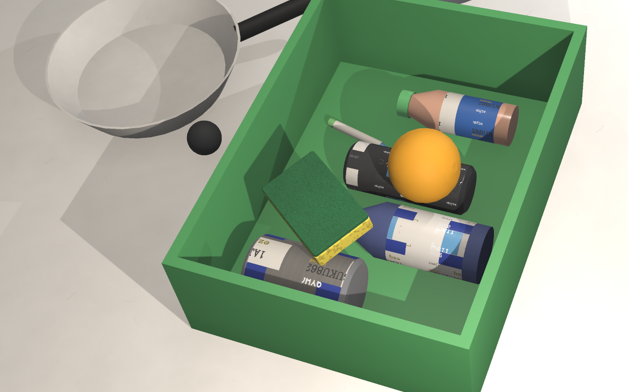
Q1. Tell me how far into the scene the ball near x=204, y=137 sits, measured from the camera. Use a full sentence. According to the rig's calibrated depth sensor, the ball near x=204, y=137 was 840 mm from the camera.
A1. The ball near x=204, y=137 sits 840 mm from the camera.

